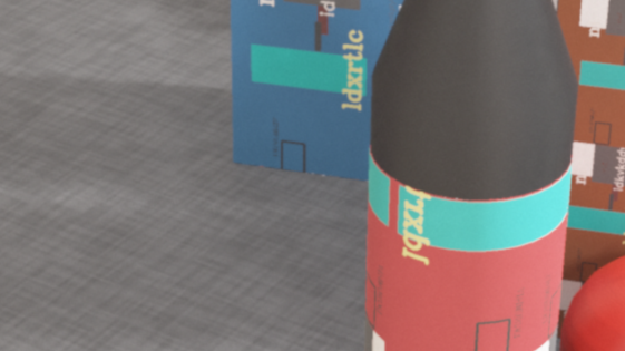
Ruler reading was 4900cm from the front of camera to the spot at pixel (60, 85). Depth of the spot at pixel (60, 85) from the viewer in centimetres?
That 4900cm doesn't fit this picture. I'd estimate 83.6cm.
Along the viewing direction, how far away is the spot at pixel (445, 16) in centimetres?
That's 51.6cm.
